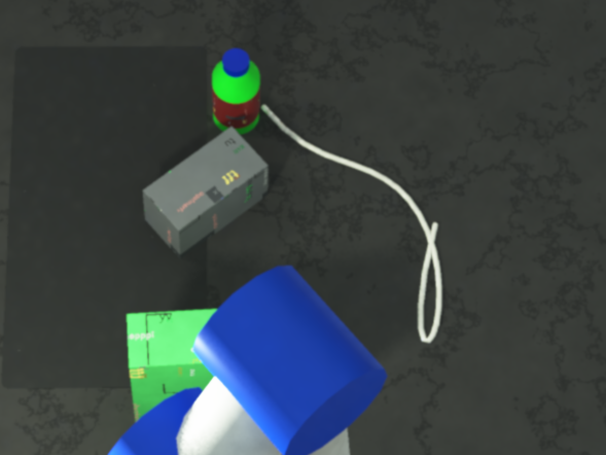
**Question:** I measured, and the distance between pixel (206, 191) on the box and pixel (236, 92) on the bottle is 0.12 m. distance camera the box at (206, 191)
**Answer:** The depth is 2.62 m.

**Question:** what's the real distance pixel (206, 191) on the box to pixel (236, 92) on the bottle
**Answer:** From what you told me, 0.12 m.

